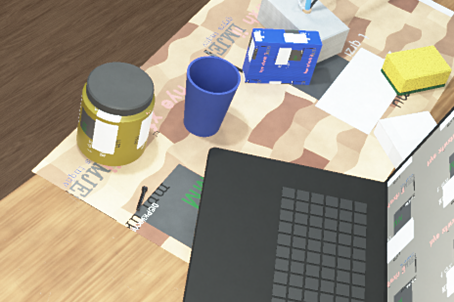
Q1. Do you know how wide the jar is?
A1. 0.3 ft.

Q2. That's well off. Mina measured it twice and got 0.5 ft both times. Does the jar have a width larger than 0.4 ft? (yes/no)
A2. Yes.

